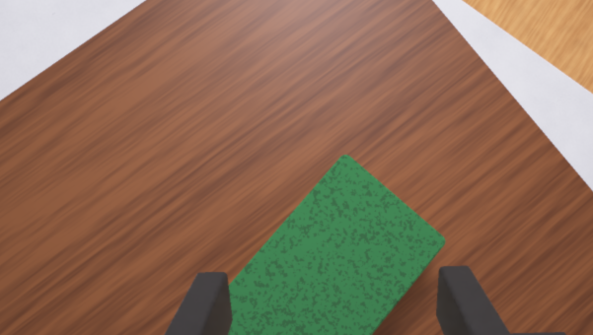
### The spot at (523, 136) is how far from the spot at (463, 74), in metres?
0.052

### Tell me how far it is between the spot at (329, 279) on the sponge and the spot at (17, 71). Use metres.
0.214

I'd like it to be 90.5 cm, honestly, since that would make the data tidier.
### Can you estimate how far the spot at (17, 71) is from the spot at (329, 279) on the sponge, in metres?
0.214

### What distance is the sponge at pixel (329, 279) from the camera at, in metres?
0.197

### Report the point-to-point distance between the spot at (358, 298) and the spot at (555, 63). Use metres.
1.017

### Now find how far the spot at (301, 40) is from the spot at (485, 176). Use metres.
0.136

